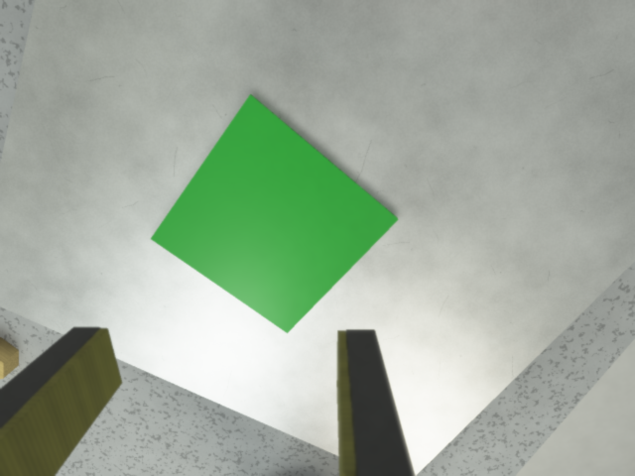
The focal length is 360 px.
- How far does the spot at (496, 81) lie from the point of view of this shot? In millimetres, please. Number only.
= 179
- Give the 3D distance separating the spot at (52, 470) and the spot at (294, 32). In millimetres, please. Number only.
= 184
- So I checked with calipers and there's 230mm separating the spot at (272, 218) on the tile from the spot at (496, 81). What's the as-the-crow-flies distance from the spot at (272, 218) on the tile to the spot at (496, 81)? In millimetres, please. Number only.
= 230
